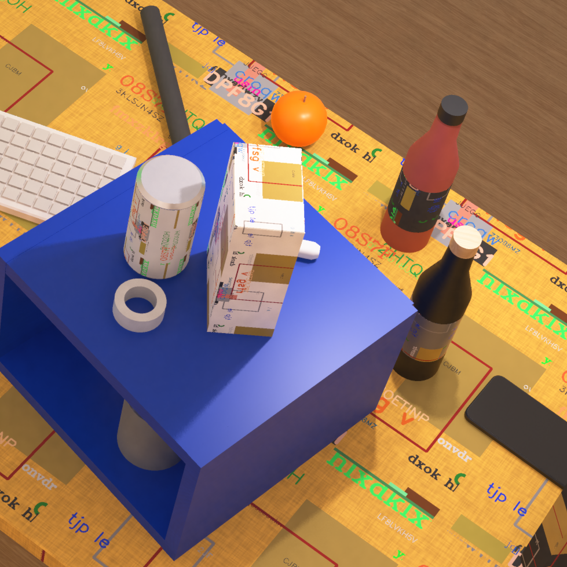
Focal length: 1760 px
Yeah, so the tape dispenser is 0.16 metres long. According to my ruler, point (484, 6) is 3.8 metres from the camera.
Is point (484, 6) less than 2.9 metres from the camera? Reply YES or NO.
NO
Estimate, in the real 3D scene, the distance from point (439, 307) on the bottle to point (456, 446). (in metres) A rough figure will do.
0.2 metres
